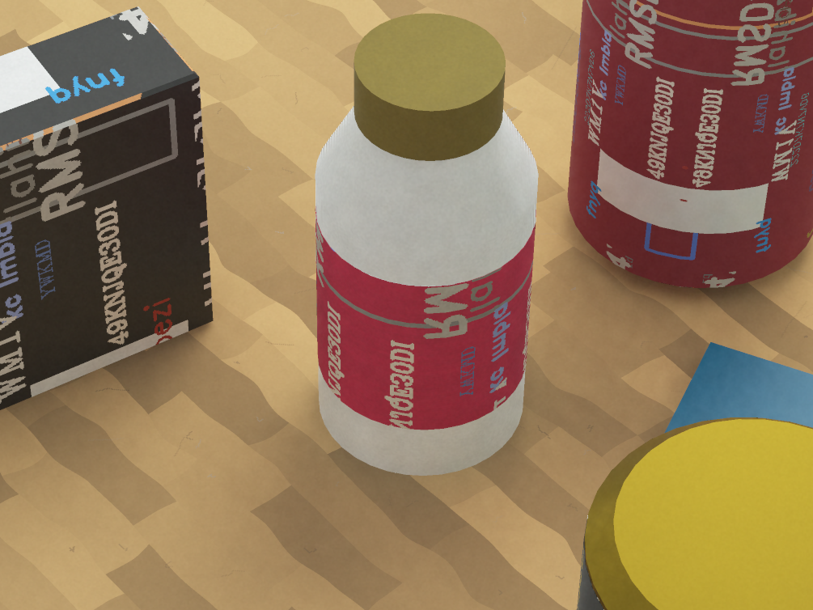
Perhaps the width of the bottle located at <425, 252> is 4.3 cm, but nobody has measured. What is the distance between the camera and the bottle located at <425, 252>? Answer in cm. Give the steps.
Actual span ≈ 4.5 cm
Opposite edges: (315, 244), (533, 244)
Apparent span = 533 - 315 = 218 px
Focal length ≈ 2610 px
Distance = focal length · actual span / apparent span = 2610 · 4.5 / 218 = 53.9 cm
